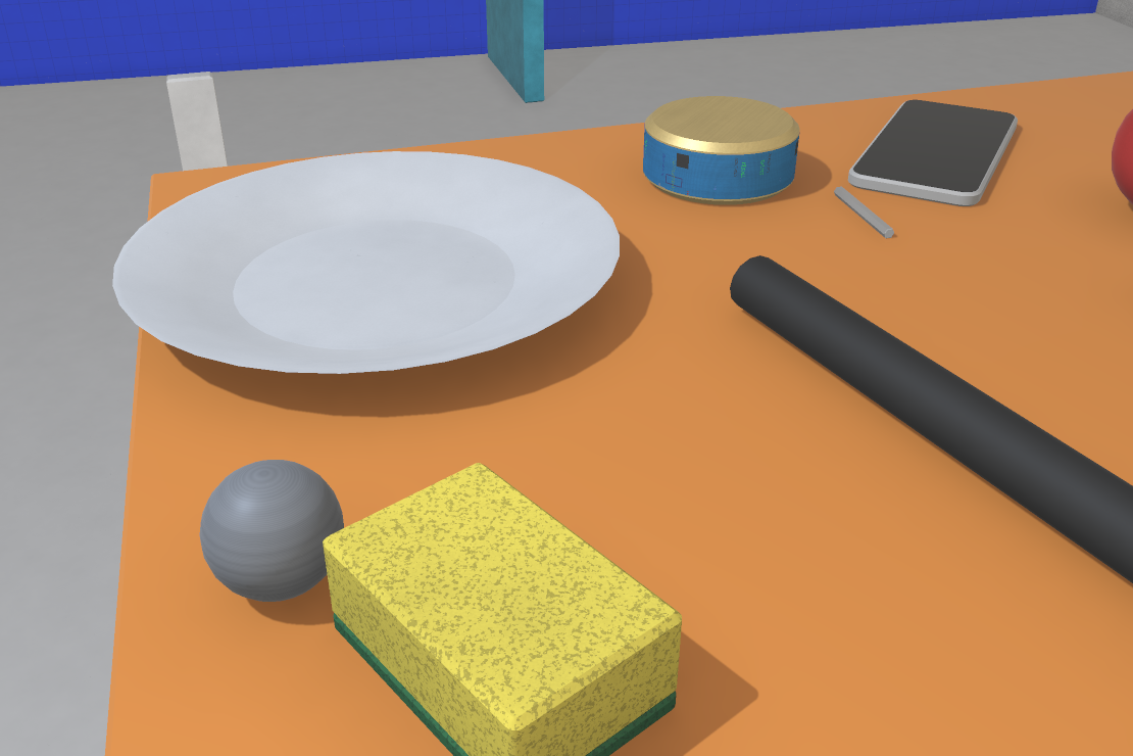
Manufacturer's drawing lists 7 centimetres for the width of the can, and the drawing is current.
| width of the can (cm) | 7 |
